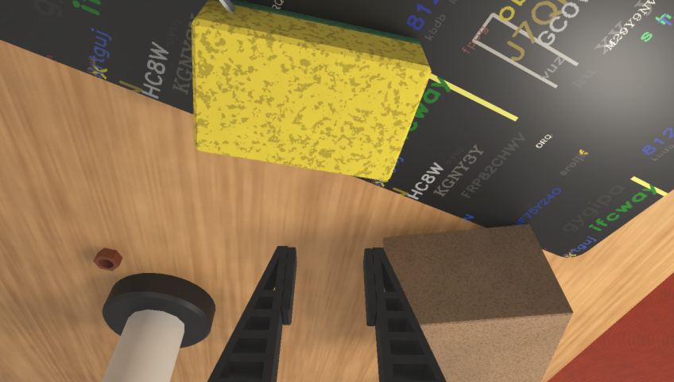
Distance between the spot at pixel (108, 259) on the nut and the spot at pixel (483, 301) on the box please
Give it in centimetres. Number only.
27.1
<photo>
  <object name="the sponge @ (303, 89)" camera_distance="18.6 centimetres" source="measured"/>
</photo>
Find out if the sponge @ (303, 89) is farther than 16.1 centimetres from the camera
Yep
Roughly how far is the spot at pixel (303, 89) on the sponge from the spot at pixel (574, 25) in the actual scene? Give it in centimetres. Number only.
13.9
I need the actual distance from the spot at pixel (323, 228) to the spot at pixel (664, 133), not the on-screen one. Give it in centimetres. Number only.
22.4
